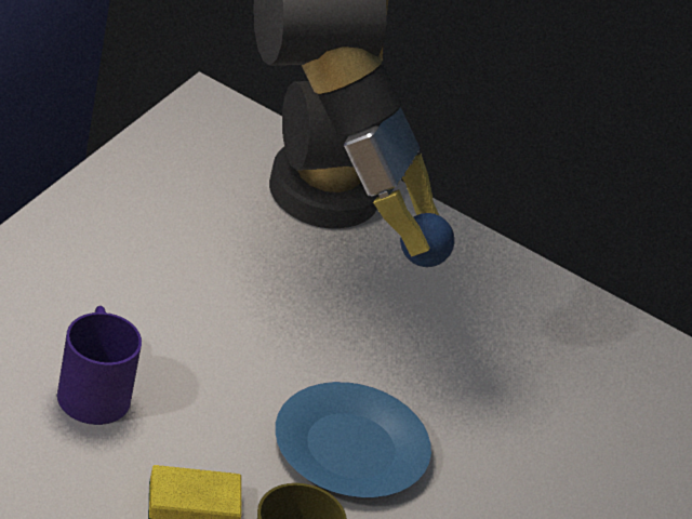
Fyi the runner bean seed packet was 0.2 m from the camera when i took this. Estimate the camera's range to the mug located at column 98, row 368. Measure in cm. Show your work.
Actual span ≈ 11.4 cm
Opposite edges: (88, 422), (108, 313)
Span in the image = sqrt((108 - 88)^2 + (422 - 313)^2) = 111 px
Focal length ≈ 2400 px
Distance = focal length * actual span / span in the image = 2400 * 11.4 / 111 = 246.5 cm
